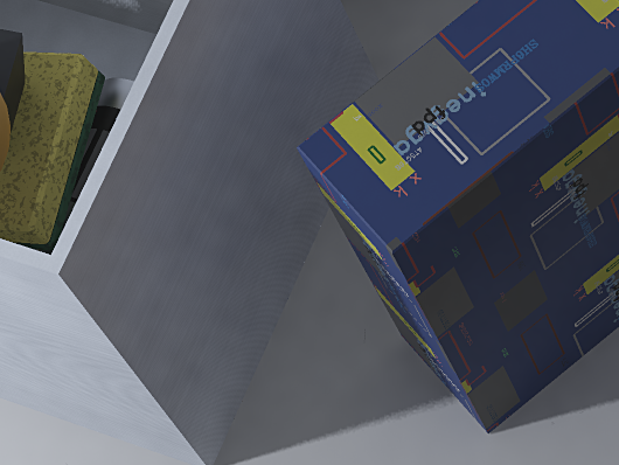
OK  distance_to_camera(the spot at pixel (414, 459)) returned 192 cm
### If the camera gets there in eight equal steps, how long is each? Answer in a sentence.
Going by the figure you gave, it's 24 cm.

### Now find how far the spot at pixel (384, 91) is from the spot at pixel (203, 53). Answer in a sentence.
It comes to 12 cm.

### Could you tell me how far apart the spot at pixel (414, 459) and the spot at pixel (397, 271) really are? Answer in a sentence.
It comes to 24 cm.

